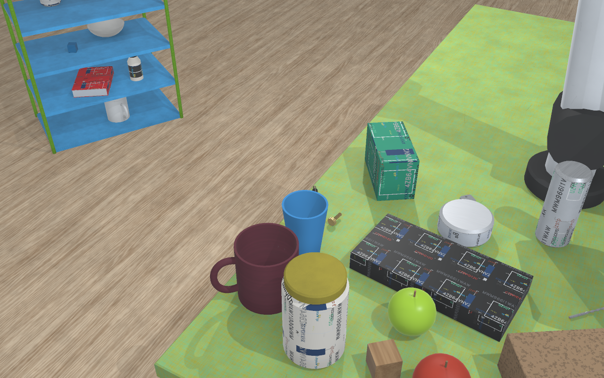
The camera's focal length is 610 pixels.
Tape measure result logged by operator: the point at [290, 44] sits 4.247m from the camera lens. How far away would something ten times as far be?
42.47m
